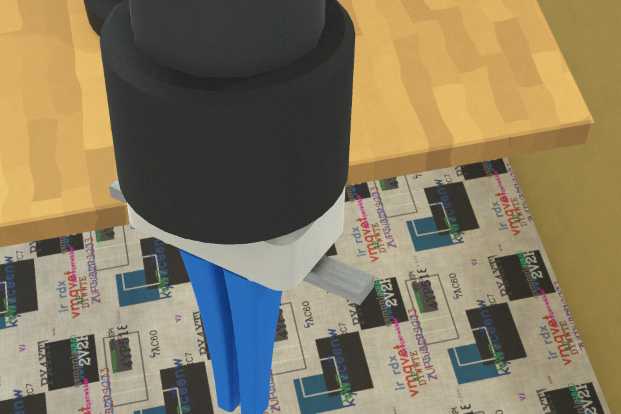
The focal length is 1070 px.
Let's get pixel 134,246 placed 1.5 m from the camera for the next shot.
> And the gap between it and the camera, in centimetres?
About 186.4 centimetres from the camera.
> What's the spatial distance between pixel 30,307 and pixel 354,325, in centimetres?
About 54.2 centimetres apart.
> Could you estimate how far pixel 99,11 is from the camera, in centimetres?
Its depth is about 87.6 centimetres.
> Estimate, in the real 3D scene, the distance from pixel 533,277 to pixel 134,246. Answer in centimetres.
Somewhere around 68.8 centimetres.
